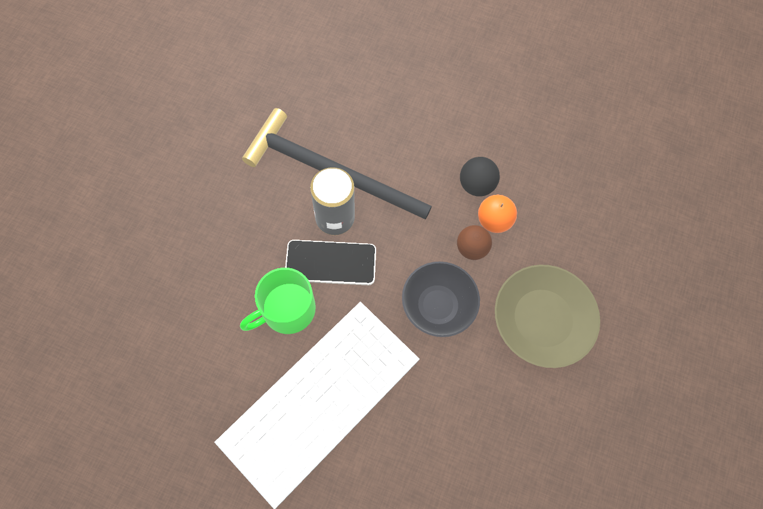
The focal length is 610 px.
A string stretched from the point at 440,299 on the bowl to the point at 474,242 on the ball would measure 106 millimeters.
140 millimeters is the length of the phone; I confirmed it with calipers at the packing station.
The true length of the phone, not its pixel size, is 140 millimeters.
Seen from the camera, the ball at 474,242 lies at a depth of 941 millimeters.
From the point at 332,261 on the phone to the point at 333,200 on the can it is 123 millimeters.
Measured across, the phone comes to 67 millimeters.
